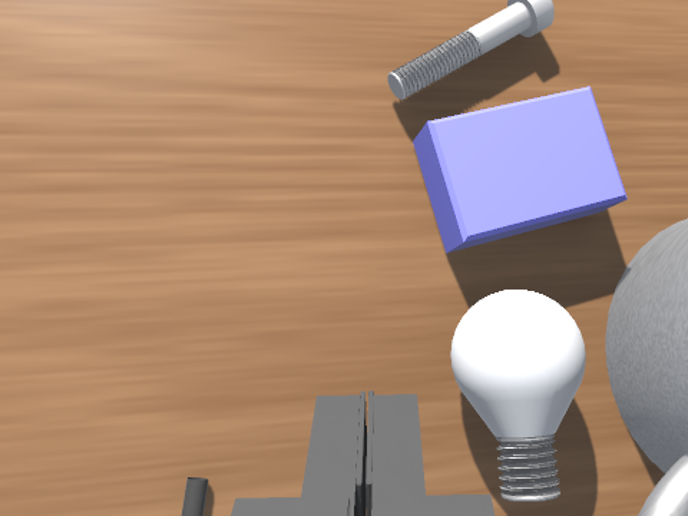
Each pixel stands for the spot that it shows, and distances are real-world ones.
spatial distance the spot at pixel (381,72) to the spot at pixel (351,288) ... 0.059 metres
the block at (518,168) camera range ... 0.17 metres
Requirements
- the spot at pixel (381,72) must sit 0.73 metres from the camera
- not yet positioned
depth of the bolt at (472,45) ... 0.182 metres
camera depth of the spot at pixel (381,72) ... 0.188 metres
